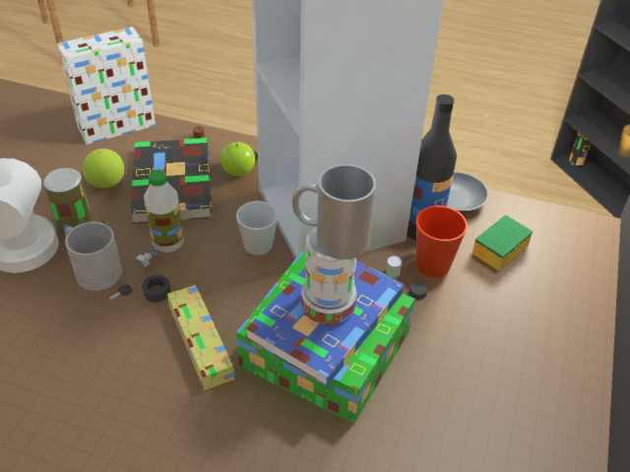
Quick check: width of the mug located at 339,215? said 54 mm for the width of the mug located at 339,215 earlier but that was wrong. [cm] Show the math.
Depth ≈ 99.4 cm
Opposite edges: (292, 206), (372, 214)
Span in the image = √((372 − 292)² + (214 − 206)²) = 80 px
Focal length ≈ 740 px
True span = depth × span in the image ÷ focal length = 99.4 × 80 ÷ 740 = 10.7 cm
